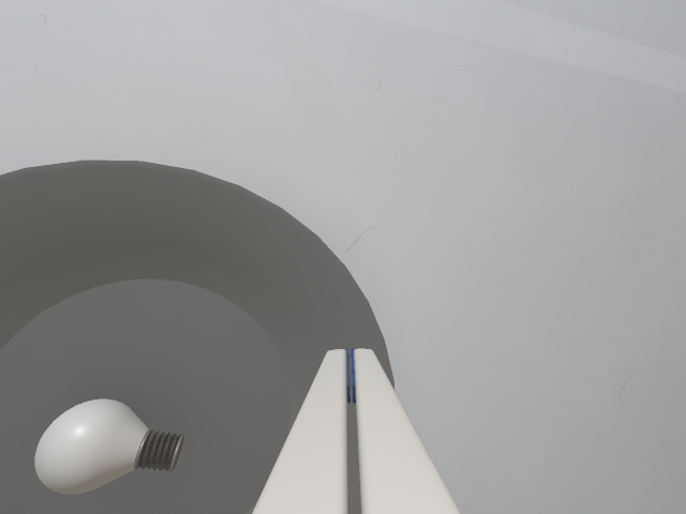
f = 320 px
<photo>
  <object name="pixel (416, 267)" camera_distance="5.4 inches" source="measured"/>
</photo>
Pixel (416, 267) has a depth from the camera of 5.4 inches.
